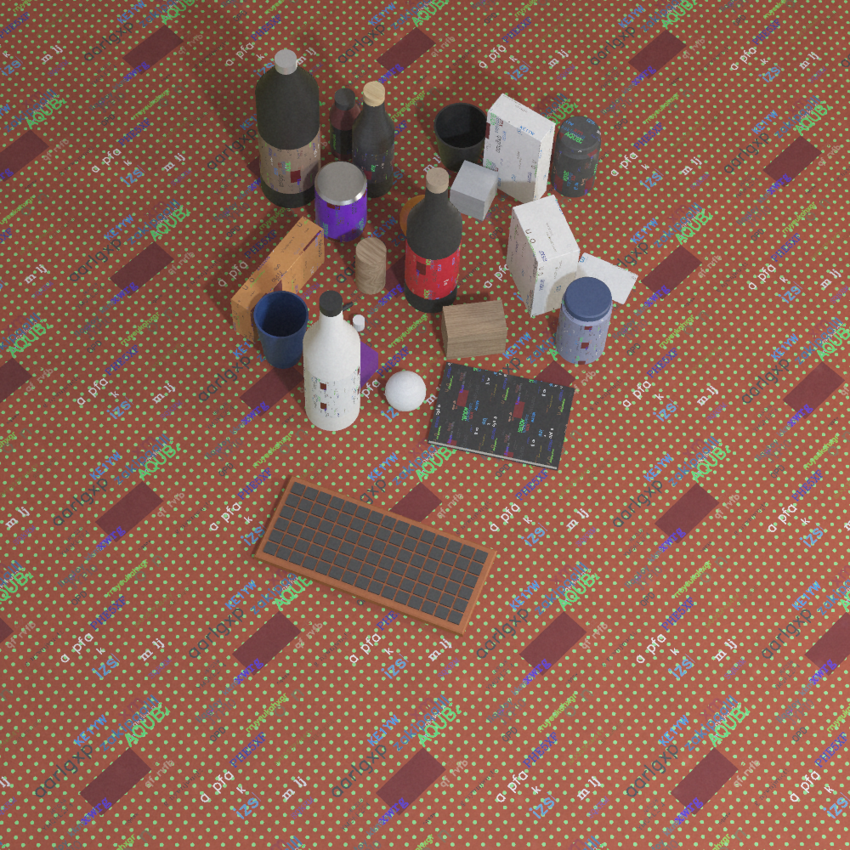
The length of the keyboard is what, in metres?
Maybe 0.3 metres.
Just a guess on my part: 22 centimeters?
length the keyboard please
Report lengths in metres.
Probably 0.3 metres.
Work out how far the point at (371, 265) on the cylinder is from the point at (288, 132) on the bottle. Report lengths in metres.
They're about 0.22 metres apart.
